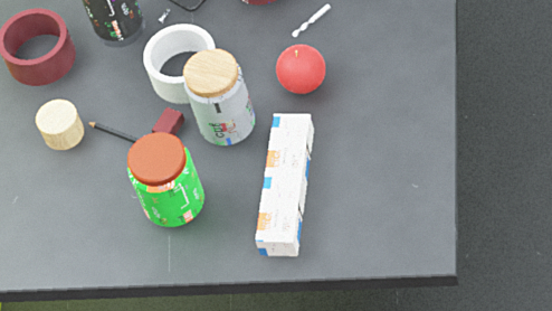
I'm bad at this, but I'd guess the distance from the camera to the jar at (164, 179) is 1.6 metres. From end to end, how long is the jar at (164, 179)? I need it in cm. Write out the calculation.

Distance from the camera ≈ 212.4 cm
Opposite edges: (146, 135), (184, 222)
Size in pixels = √((184 - 146)² + (222 - 135)²) = 95 px
Focal length ≈ 1750 px
Real size = distance from the camera · size in pixels / focal length = 212.4 · 95 / 1750 = 11.5 cm
